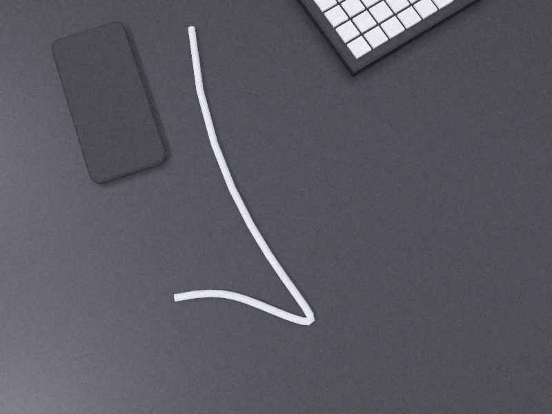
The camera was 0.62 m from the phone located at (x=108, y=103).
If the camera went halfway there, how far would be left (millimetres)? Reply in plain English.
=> That would be 310mm.
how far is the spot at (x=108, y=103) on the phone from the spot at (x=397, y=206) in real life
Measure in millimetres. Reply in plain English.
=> I get 278mm.
